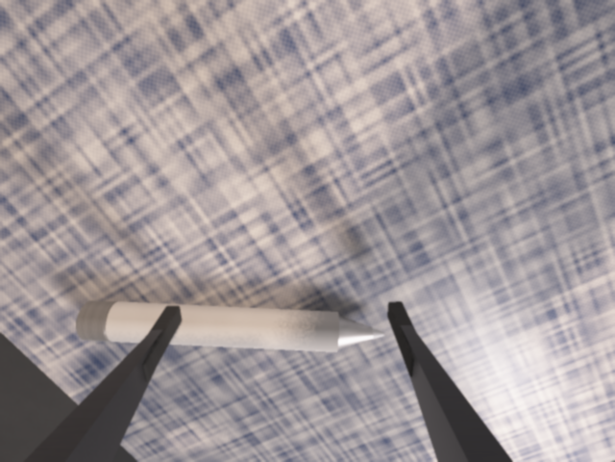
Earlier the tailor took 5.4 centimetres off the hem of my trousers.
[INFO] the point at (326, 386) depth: 18.4 centimetres
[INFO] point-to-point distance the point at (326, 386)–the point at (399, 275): 7 centimetres
